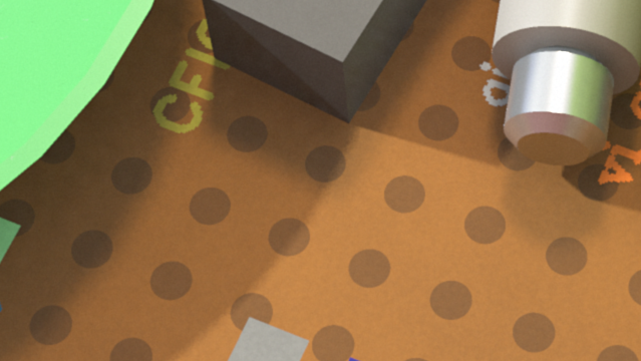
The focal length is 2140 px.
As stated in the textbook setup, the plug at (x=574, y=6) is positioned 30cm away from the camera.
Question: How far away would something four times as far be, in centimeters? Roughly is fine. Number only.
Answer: 120

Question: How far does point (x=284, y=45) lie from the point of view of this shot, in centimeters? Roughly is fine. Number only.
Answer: 31

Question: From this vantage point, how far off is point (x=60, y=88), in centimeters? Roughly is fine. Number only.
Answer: 30

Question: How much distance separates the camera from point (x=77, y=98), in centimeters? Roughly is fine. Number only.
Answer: 30

